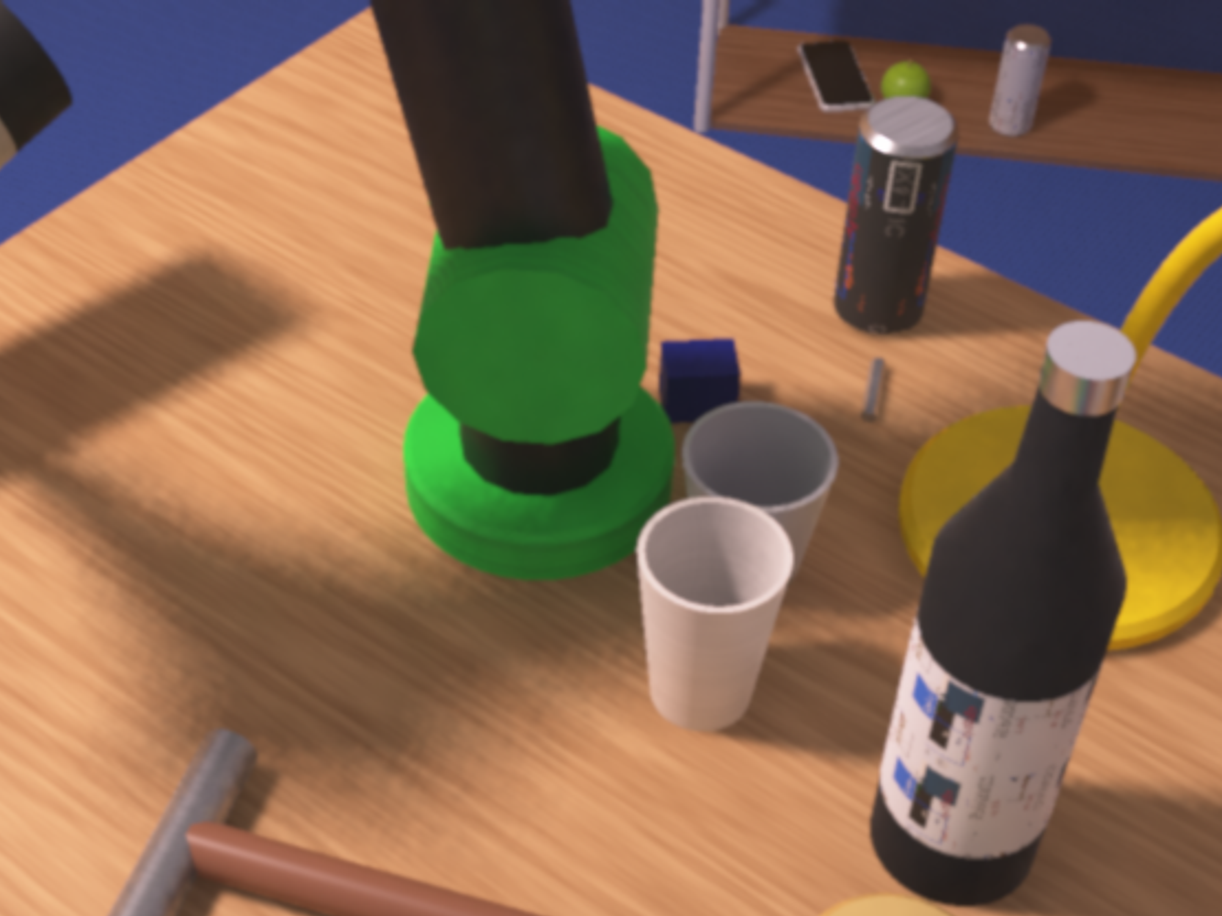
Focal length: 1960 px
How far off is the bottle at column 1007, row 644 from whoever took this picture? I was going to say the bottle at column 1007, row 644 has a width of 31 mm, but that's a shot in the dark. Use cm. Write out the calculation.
Actual span ~ 7.3 cm
Endpoints: (925, 582), (1109, 643)
Span in pixels = sqrt((1109 - 925)**2 + (643 - 582)**2) = 194 px
Depth = focal length * actual span / span in pixels = 1960 * 7.3 / 194 = 73.8 cm
